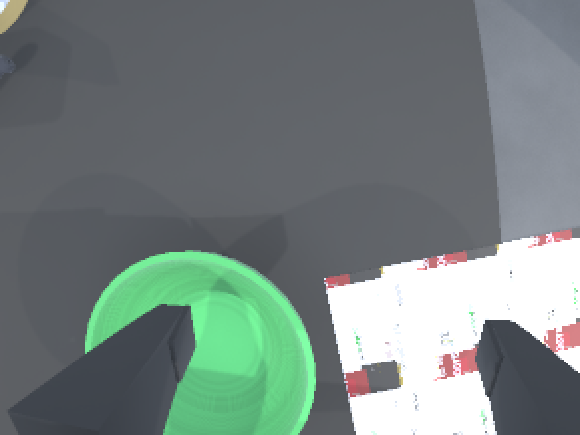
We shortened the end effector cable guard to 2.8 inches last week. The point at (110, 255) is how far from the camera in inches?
9.5 inches
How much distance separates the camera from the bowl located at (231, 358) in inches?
9.2 inches
